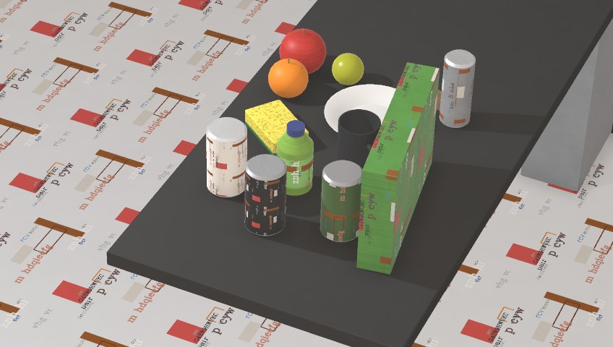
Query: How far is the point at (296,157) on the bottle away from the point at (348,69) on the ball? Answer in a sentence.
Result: From the point at (296,157) on the bottle to the point at (348,69) on the ball it is 0.31 metres.
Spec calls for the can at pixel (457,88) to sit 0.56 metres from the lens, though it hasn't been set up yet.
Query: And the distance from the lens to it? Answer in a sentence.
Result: Measured from the camera, the can at pixel (457,88) is 3.36 metres away.
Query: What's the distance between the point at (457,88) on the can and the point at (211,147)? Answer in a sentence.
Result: The Euclidean distance from the point at (457,88) on the can to the point at (211,147) measures 0.45 metres.
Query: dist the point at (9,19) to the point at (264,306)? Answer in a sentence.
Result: A string stretched from the point at (9,19) to the point at (264,306) would measure 2.35 metres.
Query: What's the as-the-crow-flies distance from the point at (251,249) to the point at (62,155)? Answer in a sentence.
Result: Going straight from the point at (251,249) to the point at (62,155) covers 1.69 metres.
